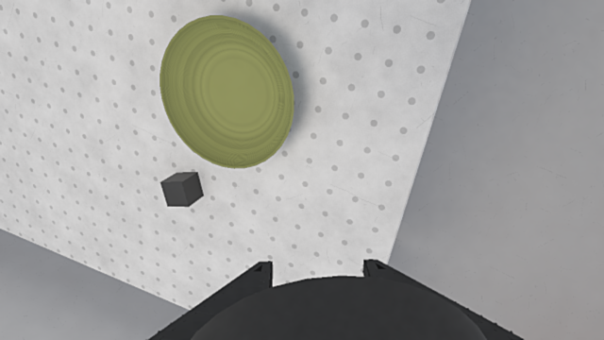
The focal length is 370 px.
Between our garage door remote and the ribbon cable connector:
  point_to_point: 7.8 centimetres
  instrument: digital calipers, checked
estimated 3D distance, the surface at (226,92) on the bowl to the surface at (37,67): 33.5 centimetres
